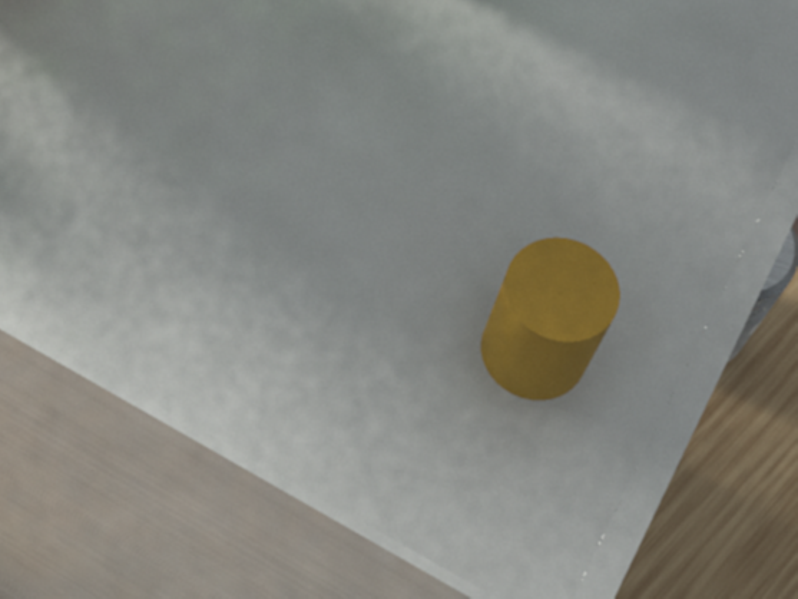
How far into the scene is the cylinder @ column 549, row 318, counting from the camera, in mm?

roughly 514 mm

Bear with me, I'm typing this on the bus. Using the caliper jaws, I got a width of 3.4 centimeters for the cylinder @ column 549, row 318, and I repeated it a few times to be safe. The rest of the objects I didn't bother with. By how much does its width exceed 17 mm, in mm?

17 mm

